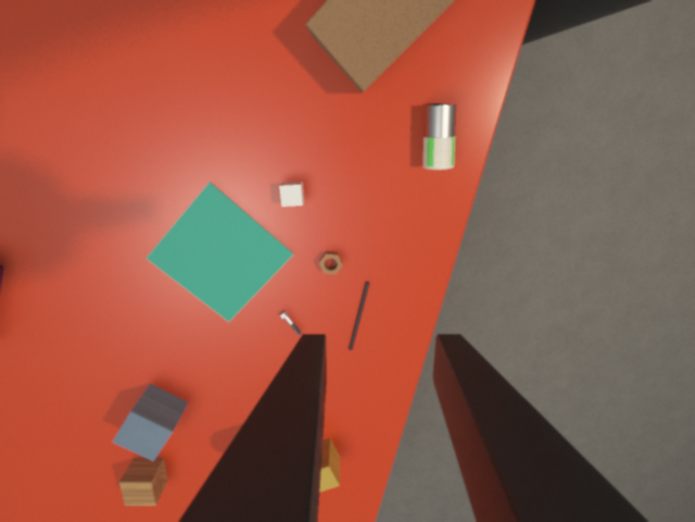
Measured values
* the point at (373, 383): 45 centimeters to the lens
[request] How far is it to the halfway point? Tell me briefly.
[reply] It works out to 22.5 centimeters.
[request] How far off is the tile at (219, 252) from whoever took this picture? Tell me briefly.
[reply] Measured from the camera, the tile at (219, 252) is 39.6 centimeters away.
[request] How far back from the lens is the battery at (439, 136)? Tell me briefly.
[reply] The camera is separated from the battery at (439, 136) by 33.9 centimeters.
